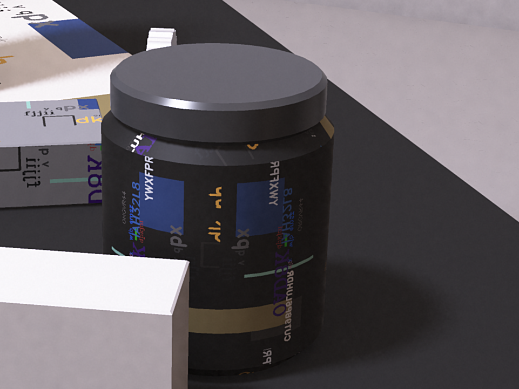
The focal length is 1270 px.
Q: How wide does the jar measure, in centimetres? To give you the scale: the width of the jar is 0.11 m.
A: 11 centimeters
